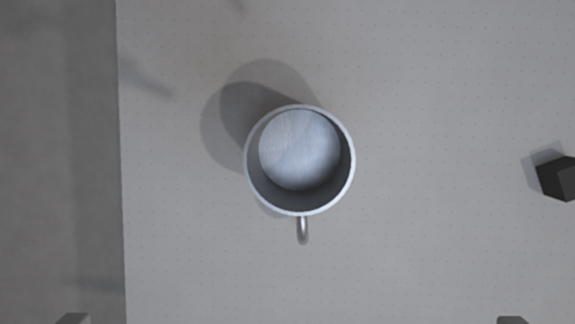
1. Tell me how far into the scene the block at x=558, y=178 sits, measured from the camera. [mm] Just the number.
320
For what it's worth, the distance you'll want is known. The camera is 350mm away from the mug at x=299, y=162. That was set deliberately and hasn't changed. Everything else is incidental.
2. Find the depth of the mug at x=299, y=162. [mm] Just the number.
350
